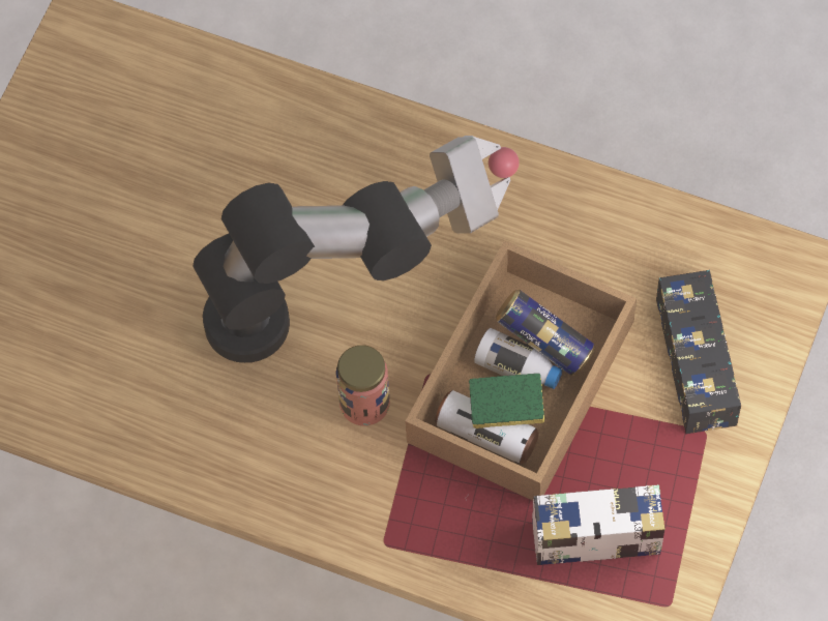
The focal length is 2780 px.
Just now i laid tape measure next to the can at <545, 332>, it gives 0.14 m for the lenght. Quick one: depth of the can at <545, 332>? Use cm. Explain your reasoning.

Real span = 14.0 cm (given)
Opposite edges: (504, 303), (586, 362)
Span in the image = √((586 - 504)² + (362 - 303)²) = 101 px
Distance = focal length · real span / span in the image = 2780 · 14.0 / 101 = 385.3 cm
